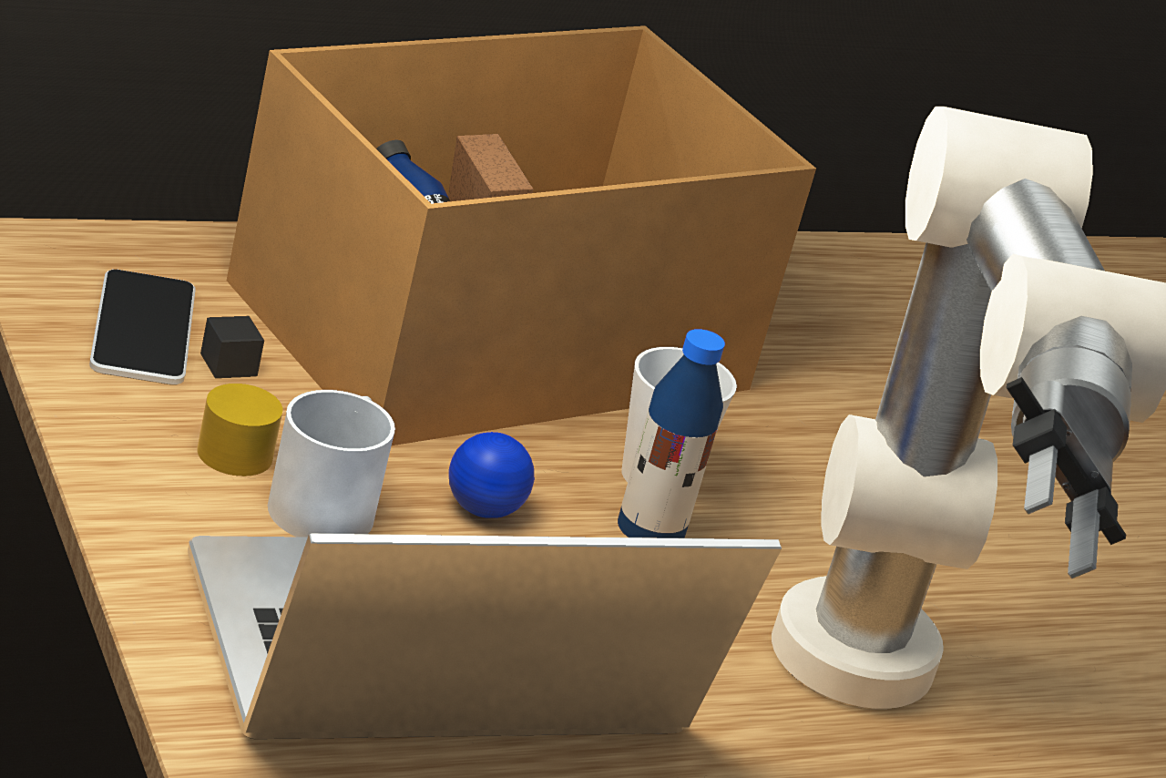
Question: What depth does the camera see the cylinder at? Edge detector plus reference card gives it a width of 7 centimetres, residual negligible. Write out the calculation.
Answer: Real size ≈ 7.0 cm, as given
Opposite edges: (202, 422), (277, 436)
Size in pixels = sqrt((277 - 202)^2 + (436 - 422)^2) = 76 px
Focal length ≈ 2900 px
Distance = focal length * real size / size in pixels = 2900 * 7.0 / 76 = 267.1 cm
